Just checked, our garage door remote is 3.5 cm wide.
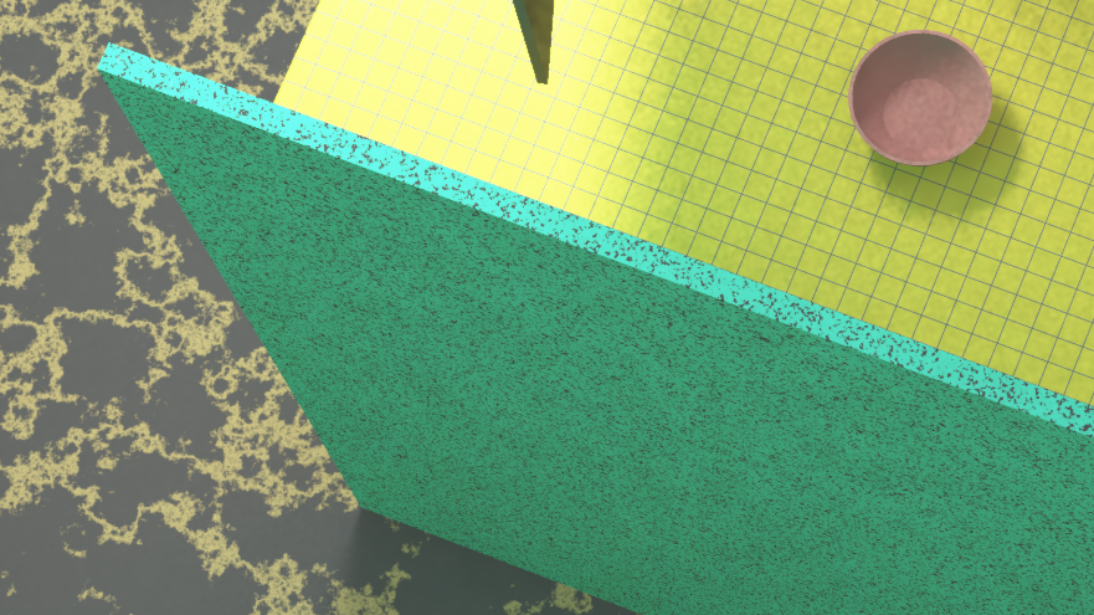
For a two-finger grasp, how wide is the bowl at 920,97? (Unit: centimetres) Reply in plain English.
The bowl at 920,97 has a width of 11 cm.
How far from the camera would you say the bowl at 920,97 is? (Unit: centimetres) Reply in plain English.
The camera is separated from the bowl at 920,97 by 303 cm.
